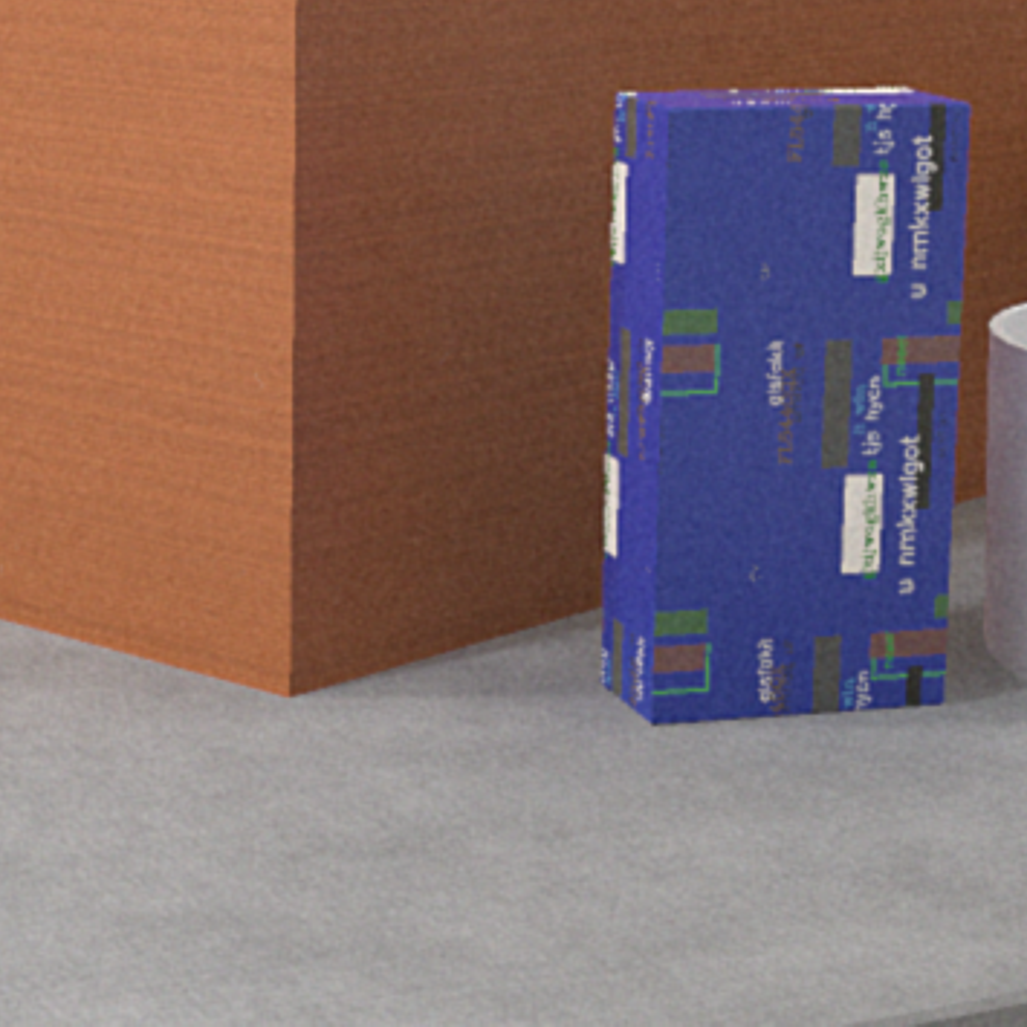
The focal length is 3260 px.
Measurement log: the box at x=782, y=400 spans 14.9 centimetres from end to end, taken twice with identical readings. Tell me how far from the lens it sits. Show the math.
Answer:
Real span ≈ 14.9 cm (as stated)
Opposite edges: (776, 716), (792, 91)
Span in pixels = √((792 − 776)² + (716 − 91)²) = 625 px
Distance = focal length × real span / span in pixels = 3260 × 14.9 / 625 = 77.7 cm
